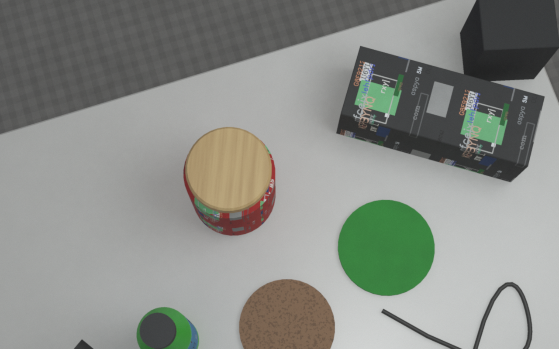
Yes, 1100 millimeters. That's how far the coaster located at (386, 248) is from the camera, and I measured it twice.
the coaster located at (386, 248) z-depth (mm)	1100
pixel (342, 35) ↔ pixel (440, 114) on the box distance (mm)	177
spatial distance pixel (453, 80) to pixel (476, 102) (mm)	35
